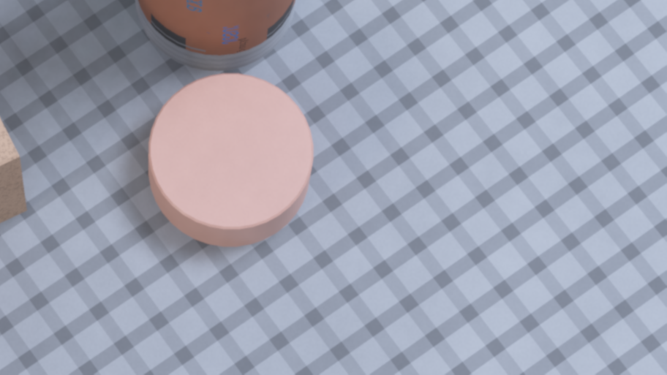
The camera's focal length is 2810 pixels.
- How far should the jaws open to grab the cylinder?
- Approximately 2.1 in.
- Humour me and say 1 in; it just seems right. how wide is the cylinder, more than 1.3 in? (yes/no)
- yes
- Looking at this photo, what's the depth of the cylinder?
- Estimated at 35.2 in.
